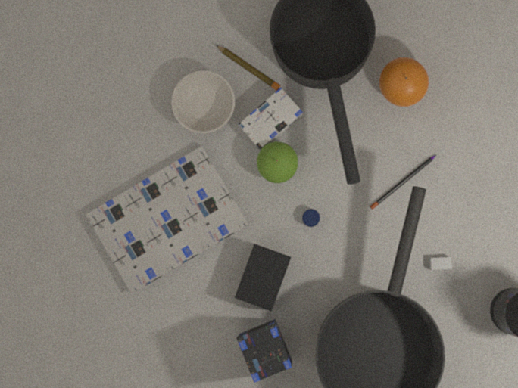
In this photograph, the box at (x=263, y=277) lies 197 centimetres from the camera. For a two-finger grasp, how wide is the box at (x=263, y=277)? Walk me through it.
Depth = 197.0 cm, as given
Edges: (244, 270), (281, 284)
Size in the image = √((281 - 244)² + (284 - 270)²) = 40 px
Focal length ≈ 1230 px
True size = depth · size in the image / focal length = 197.0 · 40 / 1230 = 6.4 cm
